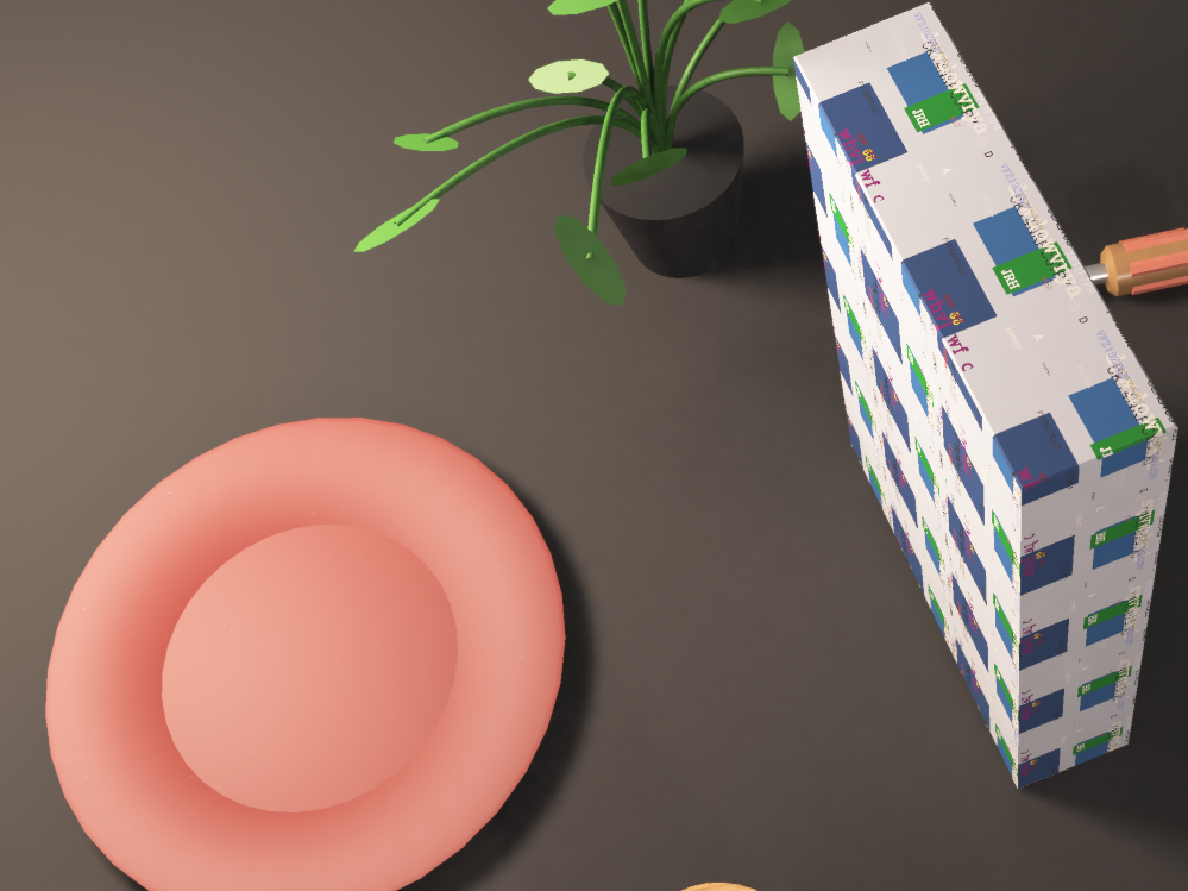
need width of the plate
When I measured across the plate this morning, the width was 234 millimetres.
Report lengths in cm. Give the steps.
Real size = 23.4 cm (given)
Answer: 23.4 cm
